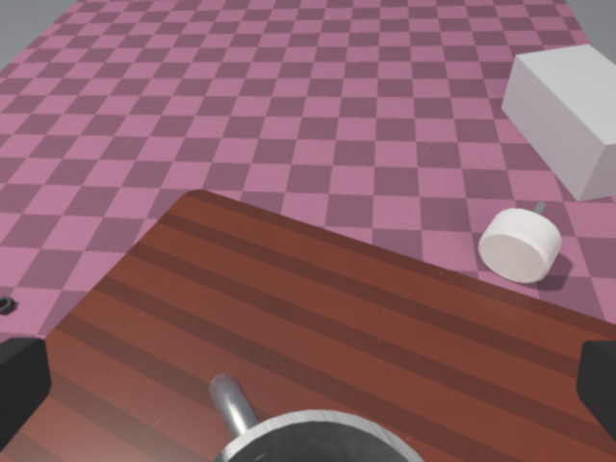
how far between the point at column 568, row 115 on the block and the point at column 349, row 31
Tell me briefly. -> Just about 10.4 inches.
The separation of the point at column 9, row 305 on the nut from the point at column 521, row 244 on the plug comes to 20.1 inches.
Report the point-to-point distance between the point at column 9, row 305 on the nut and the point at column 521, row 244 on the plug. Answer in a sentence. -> The stated value is 20.1 inches.
